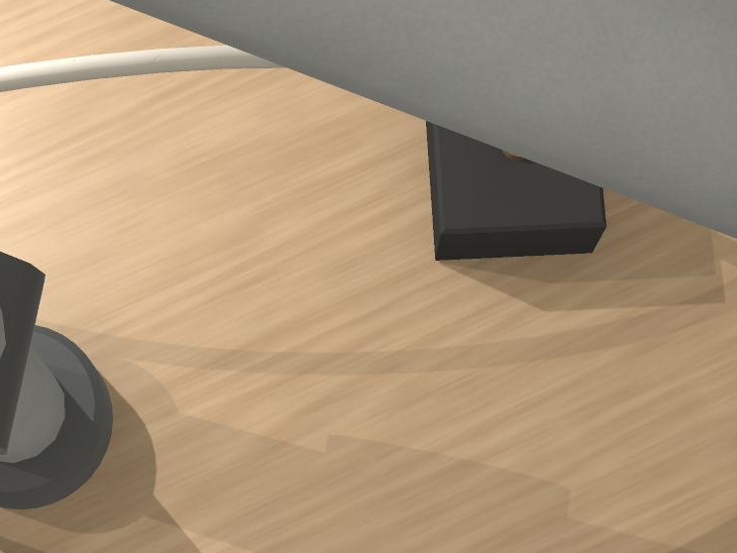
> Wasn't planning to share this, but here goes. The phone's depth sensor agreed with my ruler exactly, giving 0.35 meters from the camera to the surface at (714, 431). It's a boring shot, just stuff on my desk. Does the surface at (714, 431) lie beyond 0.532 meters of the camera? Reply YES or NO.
NO.
